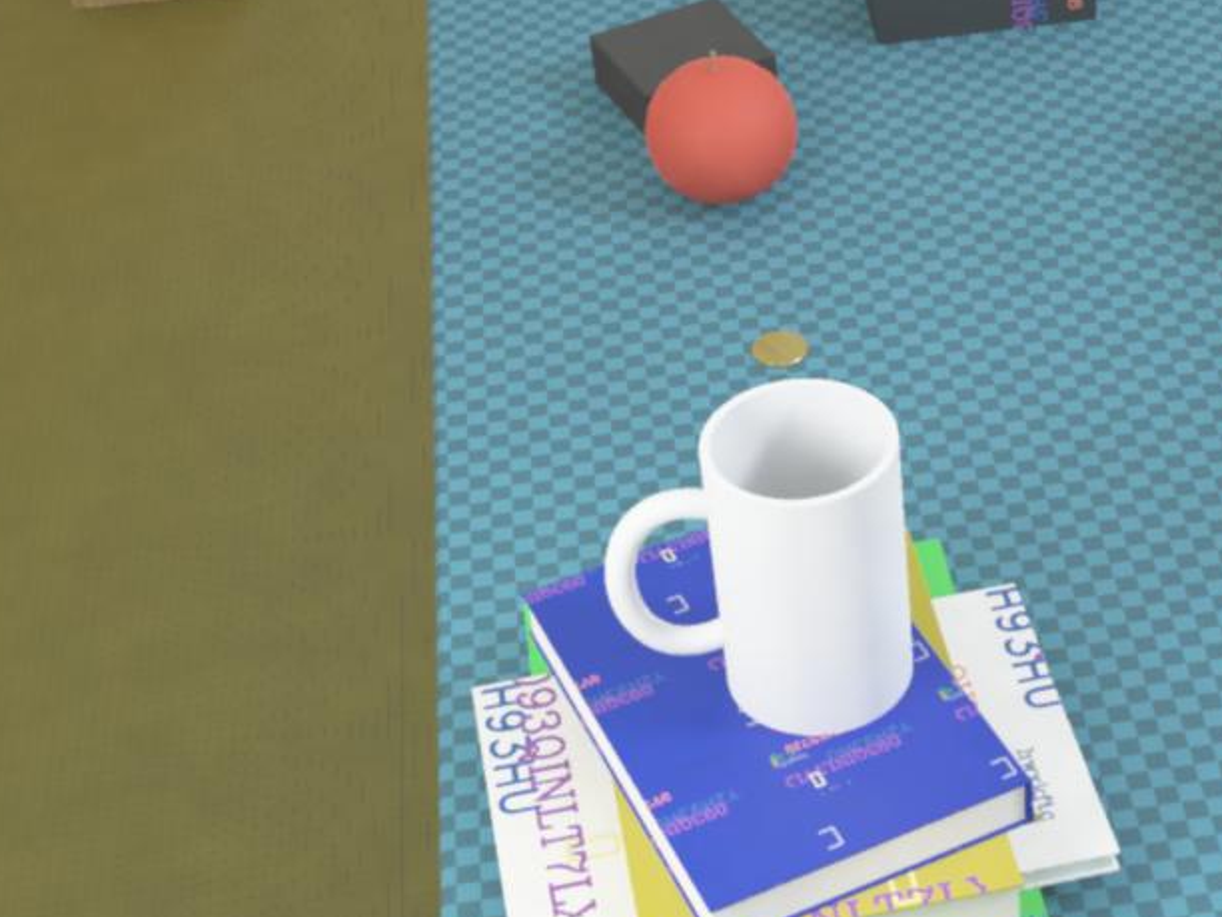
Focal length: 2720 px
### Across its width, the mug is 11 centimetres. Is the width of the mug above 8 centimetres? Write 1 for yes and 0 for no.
1

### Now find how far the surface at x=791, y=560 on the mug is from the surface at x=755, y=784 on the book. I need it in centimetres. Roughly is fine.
Roughly 9 centimetres.

